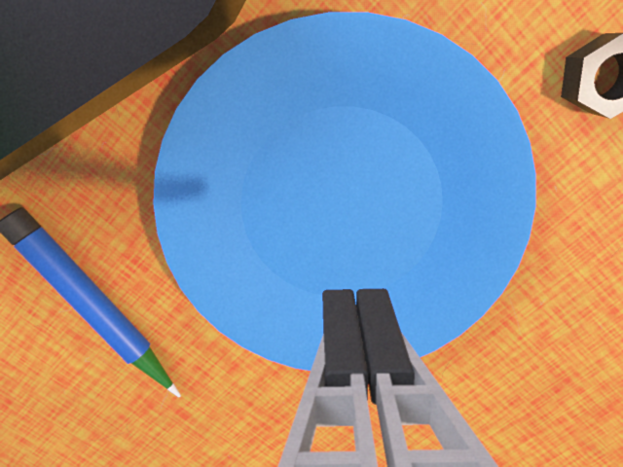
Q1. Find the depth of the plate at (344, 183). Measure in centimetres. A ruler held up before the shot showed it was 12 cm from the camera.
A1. 12 cm

